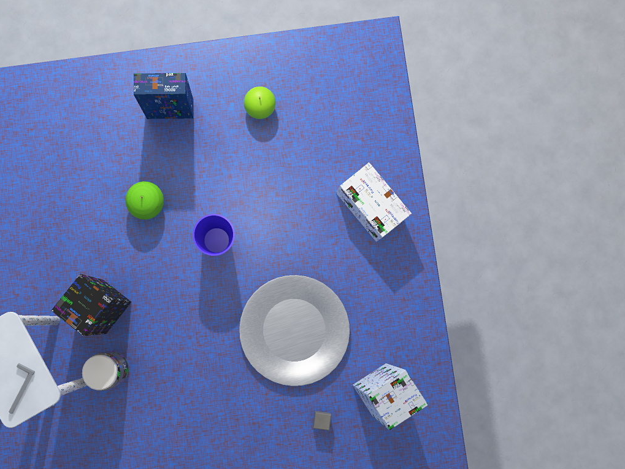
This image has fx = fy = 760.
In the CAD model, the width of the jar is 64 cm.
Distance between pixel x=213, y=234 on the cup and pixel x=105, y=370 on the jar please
approx. 332 millimeters
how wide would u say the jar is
About 64 millimeters, going by the photo. Is 64 cm a typo?
